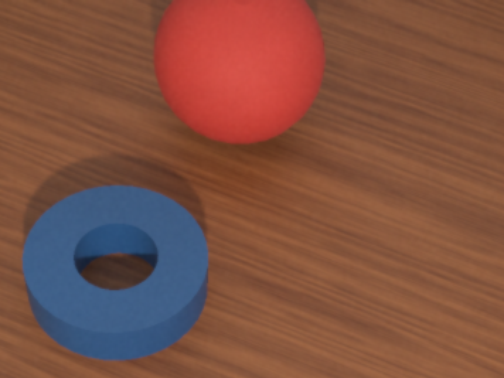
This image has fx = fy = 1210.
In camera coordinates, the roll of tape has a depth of 477mm.
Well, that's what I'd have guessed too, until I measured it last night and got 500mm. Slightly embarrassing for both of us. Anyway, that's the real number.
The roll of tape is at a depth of 500mm.
